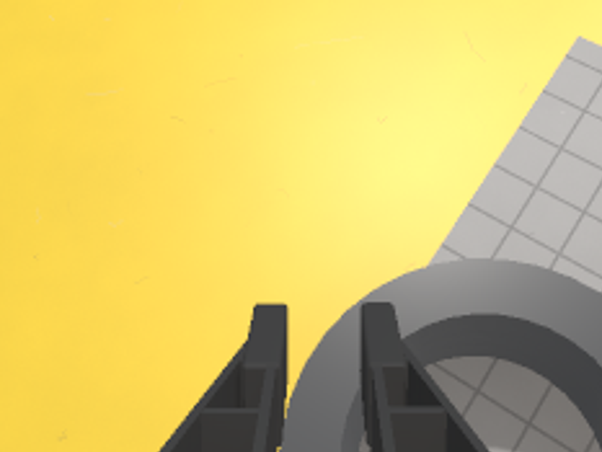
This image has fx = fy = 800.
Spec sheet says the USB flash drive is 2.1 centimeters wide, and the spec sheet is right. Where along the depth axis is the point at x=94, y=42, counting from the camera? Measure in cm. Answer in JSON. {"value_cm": 33}
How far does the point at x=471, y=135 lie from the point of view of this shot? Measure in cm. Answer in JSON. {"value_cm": 29}
